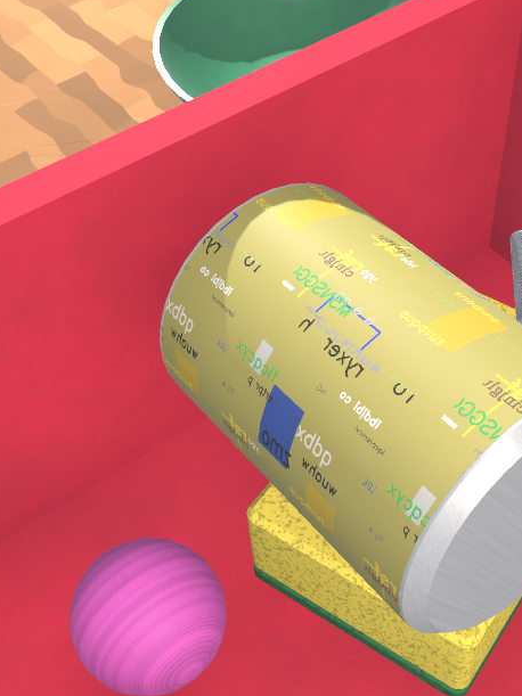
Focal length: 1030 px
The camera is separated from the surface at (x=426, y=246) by 37.8 centimetres.
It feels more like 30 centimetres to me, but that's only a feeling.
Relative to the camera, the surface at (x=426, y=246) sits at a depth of 37.8 centimetres.
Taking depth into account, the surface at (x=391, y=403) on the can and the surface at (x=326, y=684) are 10.7 centimetres apart.
